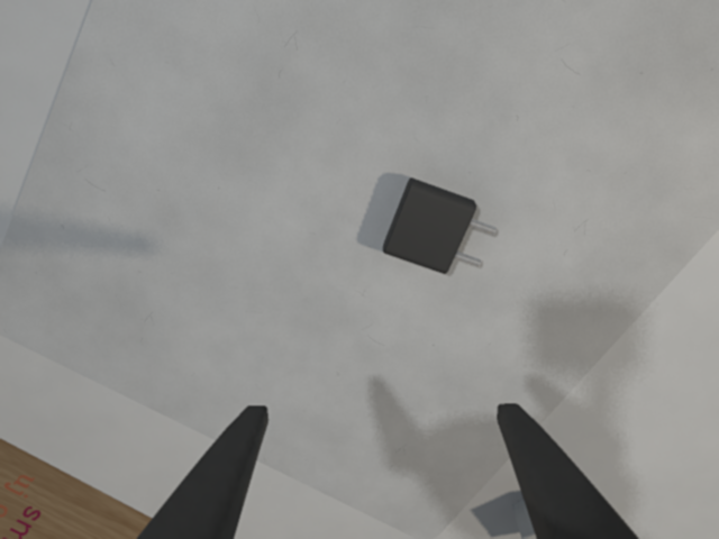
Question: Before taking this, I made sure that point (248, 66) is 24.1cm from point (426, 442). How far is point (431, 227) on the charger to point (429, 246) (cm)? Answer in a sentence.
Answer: I get 1 centimeter.

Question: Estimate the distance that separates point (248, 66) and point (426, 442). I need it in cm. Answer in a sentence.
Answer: It comes to 24.1 centimeters.

